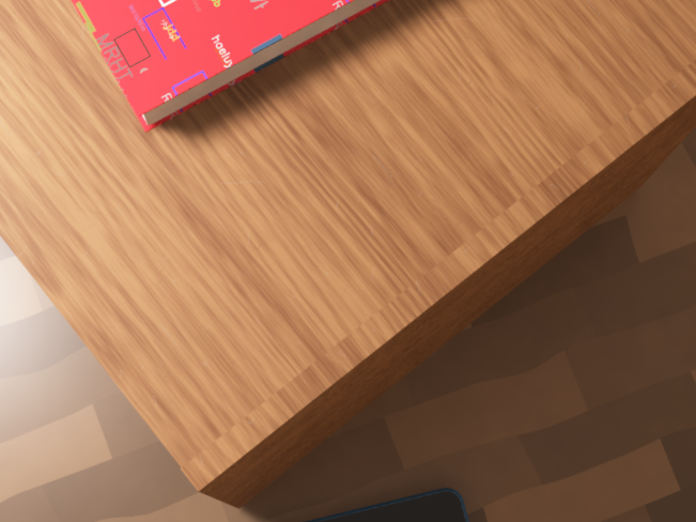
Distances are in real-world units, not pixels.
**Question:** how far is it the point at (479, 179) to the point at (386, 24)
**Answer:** Approximately 7cm.

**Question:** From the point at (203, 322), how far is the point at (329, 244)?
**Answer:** Around 6cm.

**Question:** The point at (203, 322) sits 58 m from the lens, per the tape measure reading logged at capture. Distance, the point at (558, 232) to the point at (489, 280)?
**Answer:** 6cm

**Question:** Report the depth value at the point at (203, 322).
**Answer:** 58 m can't be right. It looks like about 58cm.

